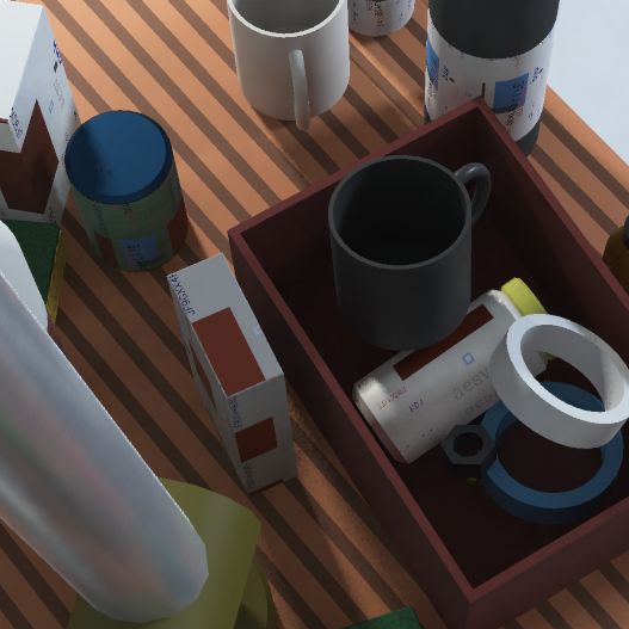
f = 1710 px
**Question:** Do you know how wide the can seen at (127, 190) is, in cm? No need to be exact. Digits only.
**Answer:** 7

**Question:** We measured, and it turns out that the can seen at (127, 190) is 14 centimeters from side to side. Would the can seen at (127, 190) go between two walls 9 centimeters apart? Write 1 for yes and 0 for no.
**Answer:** 0

